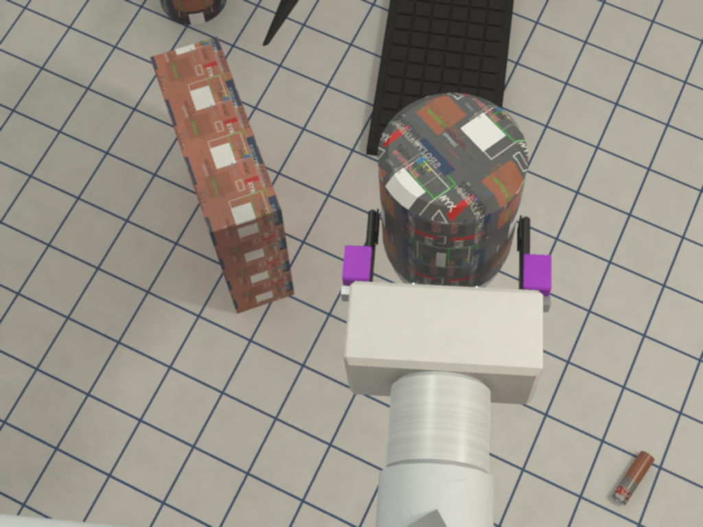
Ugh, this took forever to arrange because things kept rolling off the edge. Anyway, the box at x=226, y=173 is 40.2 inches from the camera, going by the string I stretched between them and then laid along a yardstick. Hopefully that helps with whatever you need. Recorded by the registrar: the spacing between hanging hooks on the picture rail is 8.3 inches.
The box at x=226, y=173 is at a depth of 40.2 inches.
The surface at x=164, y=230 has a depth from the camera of 50.7 inches.
